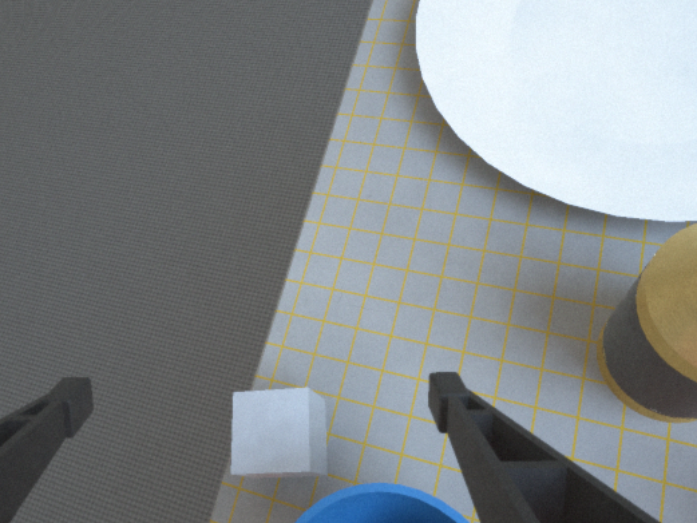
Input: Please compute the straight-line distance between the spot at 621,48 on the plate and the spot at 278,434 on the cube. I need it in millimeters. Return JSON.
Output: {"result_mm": 289}
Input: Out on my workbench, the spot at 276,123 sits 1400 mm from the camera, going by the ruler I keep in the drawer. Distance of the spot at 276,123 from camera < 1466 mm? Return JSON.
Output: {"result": true}
